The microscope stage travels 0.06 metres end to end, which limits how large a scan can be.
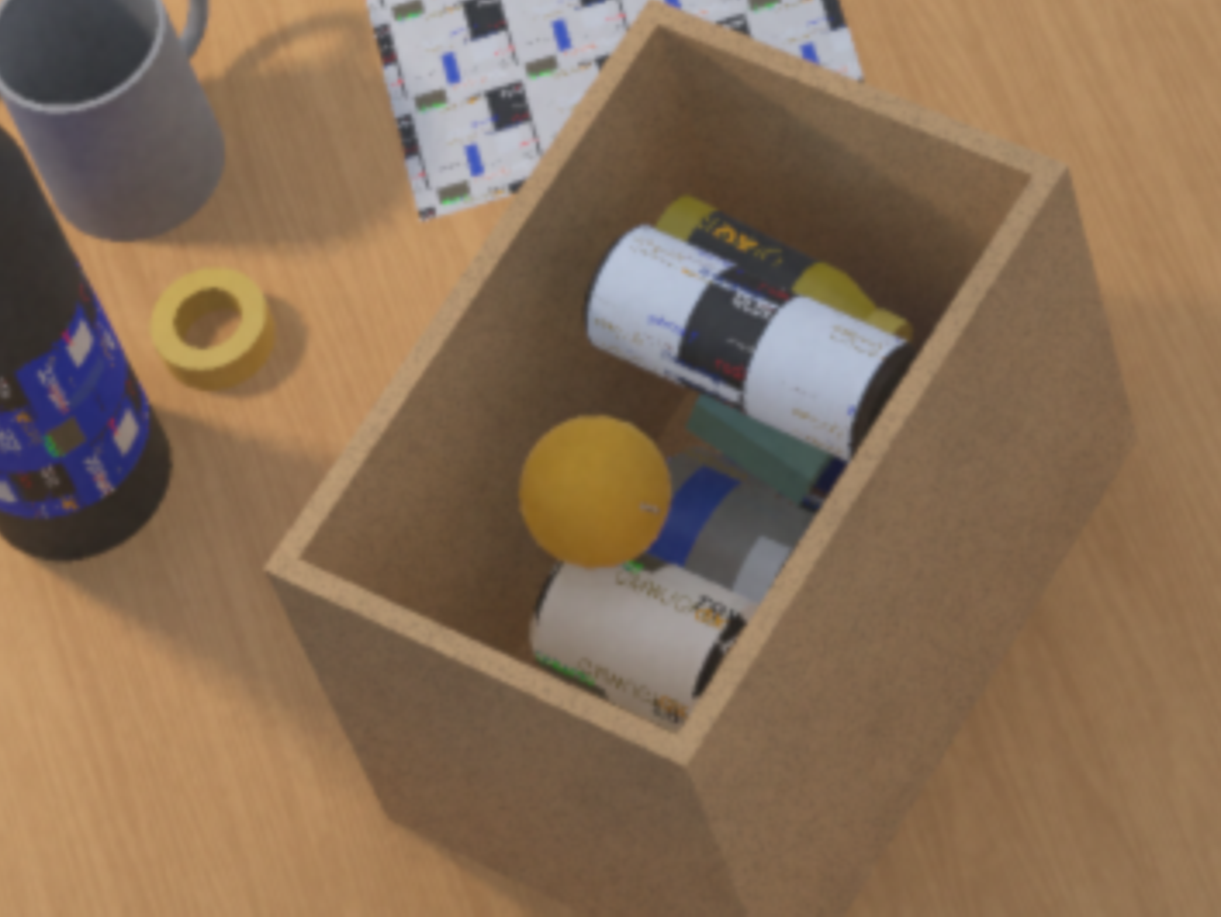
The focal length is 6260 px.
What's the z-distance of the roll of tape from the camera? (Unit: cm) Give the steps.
Actual span ≈ 5.1 cm
Opposite edges: (161, 355), (263, 304)
Span in the image = sqrt((263 - 161)^2 + (355 - 304)^2) = 114 px
Distance = focal length * actual span / span in the image = 6260 * 5.1 / 114 = 280.1 cm
